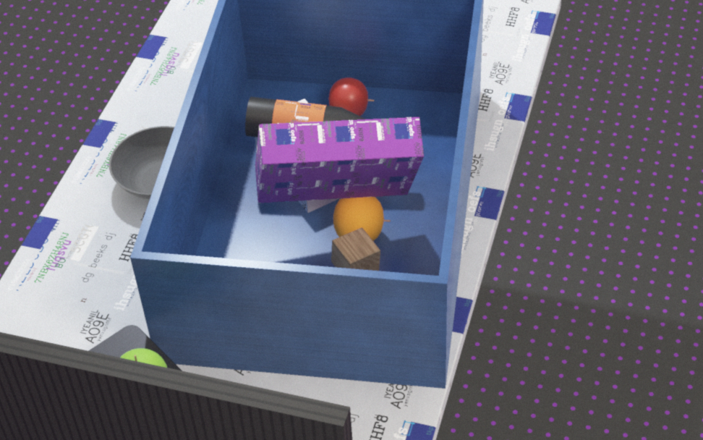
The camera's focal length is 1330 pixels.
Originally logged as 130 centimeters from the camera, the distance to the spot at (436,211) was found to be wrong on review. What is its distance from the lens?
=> 201 centimeters.
